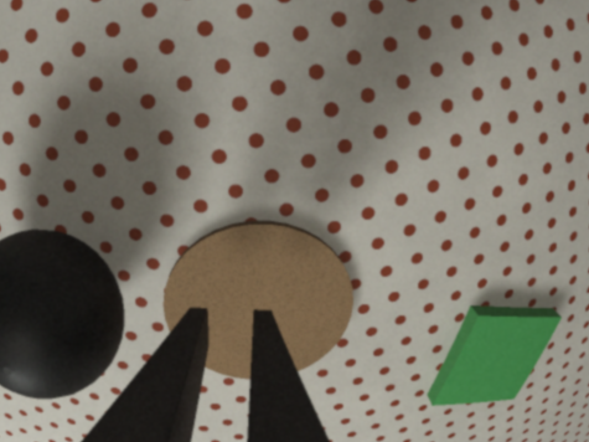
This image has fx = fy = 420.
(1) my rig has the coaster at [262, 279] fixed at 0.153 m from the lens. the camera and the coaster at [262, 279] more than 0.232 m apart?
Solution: No
